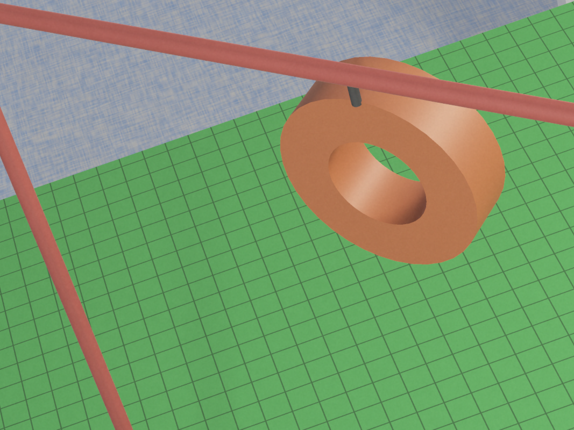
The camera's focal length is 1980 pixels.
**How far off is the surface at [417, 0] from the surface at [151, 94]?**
38.2 cm or so.

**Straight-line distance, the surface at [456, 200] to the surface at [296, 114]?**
Estimated: 5.3 cm.

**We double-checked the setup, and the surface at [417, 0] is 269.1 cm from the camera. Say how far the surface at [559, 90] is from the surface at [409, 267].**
Straight line: 16.3 cm.

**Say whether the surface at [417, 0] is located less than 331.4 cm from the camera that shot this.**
yes

